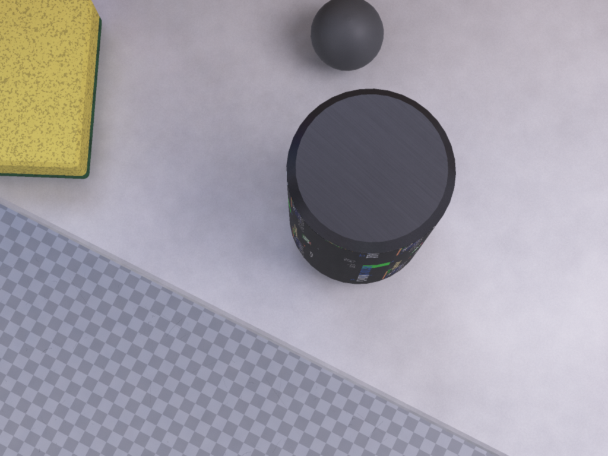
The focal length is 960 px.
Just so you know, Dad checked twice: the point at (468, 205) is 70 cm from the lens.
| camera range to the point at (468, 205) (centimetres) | 70 |
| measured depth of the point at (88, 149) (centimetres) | 70 |
